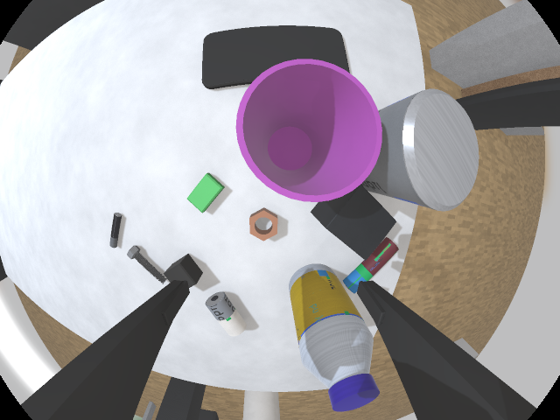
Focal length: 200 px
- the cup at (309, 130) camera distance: 16.8 cm
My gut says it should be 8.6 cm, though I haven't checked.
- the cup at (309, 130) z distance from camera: 16.8 cm
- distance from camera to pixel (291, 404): 146.4 cm
